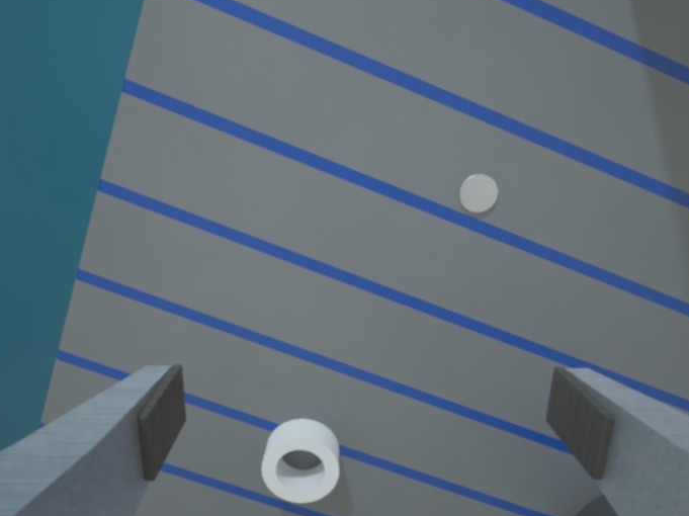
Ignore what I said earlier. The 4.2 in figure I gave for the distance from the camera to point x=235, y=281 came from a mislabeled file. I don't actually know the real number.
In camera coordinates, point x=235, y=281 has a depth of 10.3 in.
